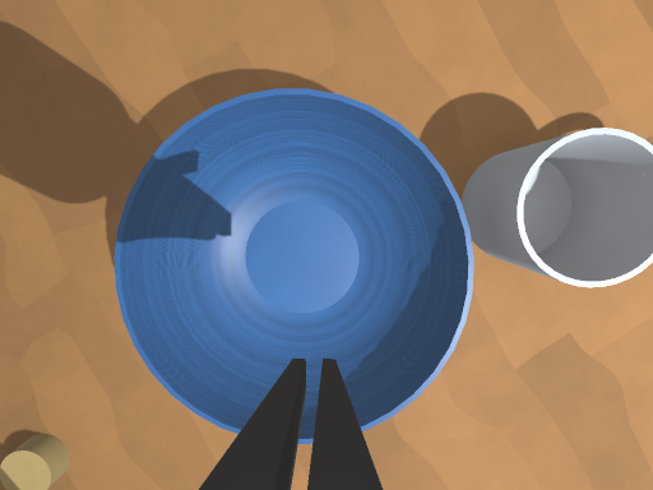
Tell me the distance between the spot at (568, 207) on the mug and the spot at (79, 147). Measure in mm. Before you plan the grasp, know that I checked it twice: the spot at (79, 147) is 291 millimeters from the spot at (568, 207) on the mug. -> 291 millimeters.
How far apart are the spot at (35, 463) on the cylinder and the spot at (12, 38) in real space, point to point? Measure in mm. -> About 253 millimeters.
